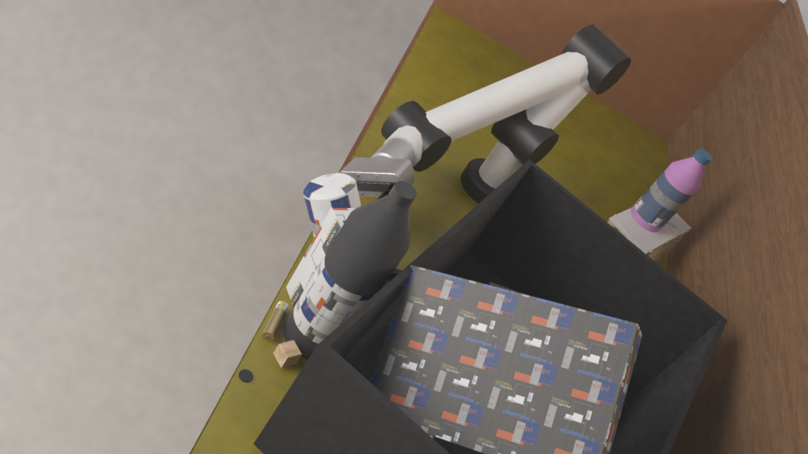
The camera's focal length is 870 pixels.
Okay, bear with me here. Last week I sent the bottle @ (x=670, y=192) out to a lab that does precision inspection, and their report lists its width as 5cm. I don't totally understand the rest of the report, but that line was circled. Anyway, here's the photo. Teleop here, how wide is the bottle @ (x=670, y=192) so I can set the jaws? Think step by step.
Real span = 5.0 cm, as given
There's nothing to calculate: the width is 5.0 cm.
